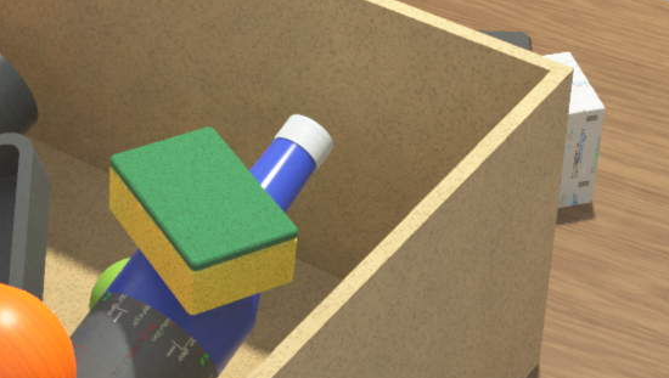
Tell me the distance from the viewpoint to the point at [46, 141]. About 134 cm.
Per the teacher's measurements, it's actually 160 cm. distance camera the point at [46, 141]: 160 cm.
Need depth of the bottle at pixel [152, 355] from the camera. About 119 cm.
